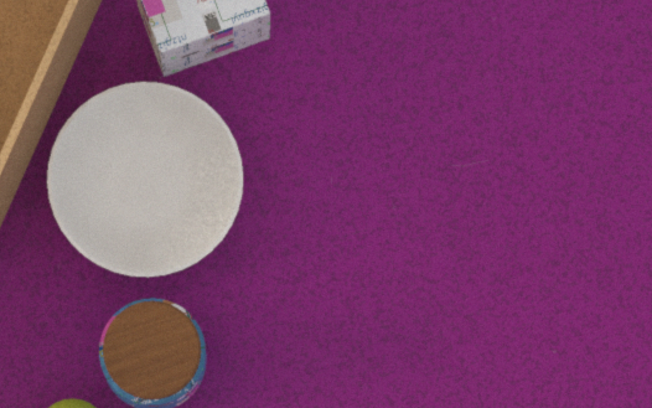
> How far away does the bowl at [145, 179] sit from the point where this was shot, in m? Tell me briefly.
Around 4.77 meters.
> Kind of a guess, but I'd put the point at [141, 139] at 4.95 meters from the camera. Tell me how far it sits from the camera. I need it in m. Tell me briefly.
4.77 meters.
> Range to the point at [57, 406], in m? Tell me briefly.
Roughly 4.71 meters.
